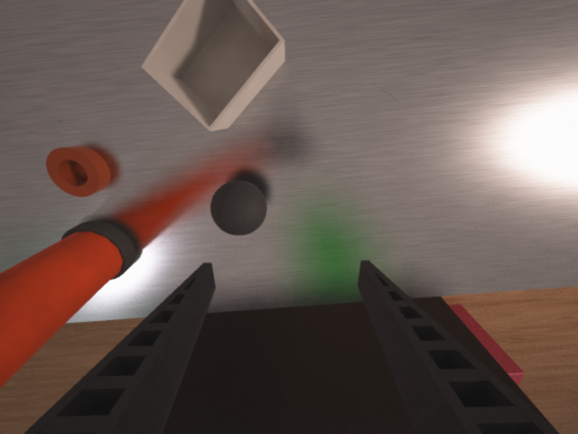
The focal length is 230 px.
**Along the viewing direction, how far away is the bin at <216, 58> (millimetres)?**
243 millimetres

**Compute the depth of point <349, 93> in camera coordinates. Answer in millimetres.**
260 millimetres

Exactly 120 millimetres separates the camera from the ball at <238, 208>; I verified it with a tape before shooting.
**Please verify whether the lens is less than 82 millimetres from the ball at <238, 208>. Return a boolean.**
false

